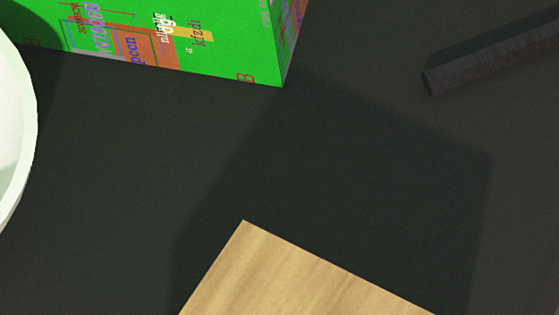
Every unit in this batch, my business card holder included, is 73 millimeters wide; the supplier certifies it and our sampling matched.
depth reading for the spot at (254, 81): 593 millimeters
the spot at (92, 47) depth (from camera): 598 millimeters
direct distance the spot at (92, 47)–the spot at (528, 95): 102 millimeters
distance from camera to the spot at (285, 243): 520 millimeters
